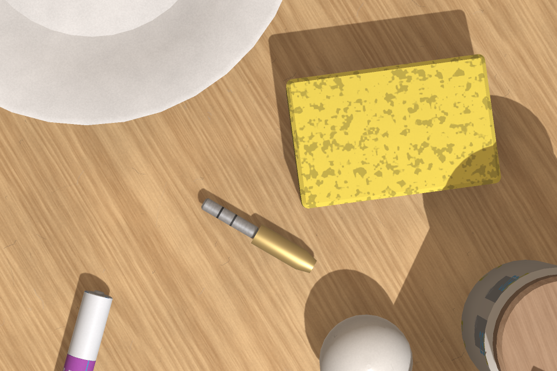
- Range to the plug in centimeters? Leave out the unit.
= 71
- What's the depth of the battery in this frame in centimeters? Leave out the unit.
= 70.7
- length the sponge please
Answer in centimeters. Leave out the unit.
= 9.5
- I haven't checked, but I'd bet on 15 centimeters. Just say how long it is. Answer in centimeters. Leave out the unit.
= 9.5
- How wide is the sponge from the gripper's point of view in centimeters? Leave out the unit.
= 6.1
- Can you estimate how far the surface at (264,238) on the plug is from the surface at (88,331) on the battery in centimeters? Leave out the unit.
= 9.6
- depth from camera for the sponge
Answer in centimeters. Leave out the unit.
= 69
